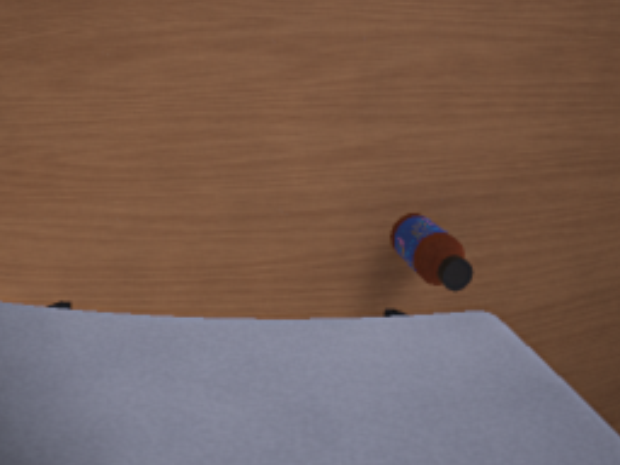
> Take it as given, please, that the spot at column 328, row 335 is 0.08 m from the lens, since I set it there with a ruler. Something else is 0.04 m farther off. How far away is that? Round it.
0.12 m
